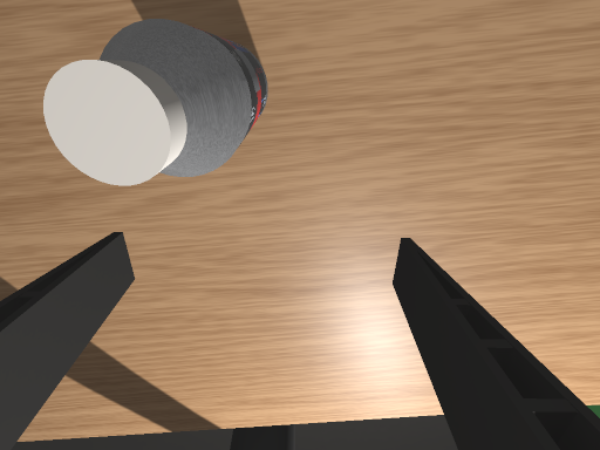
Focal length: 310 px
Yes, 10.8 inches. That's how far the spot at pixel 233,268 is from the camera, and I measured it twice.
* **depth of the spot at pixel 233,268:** 10.8 inches
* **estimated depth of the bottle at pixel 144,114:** 2.9 inches
